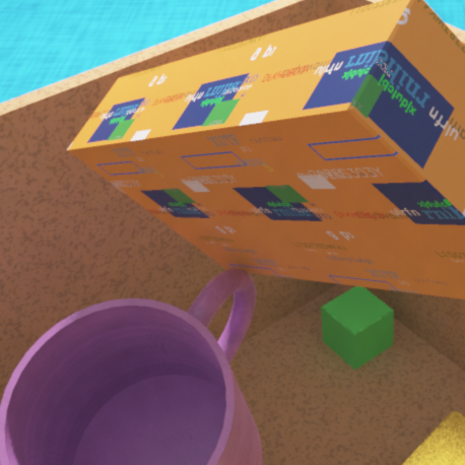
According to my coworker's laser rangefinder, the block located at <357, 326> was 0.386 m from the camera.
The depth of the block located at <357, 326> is 0.386 m.
